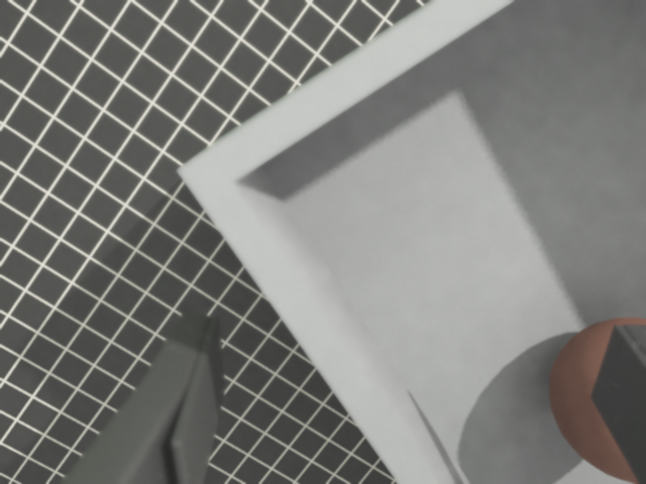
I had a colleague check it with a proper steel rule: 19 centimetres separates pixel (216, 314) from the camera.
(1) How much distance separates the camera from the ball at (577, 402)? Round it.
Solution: 17 centimetres.
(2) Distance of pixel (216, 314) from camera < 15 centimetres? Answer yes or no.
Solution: No.
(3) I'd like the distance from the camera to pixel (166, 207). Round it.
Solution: 18 centimetres.
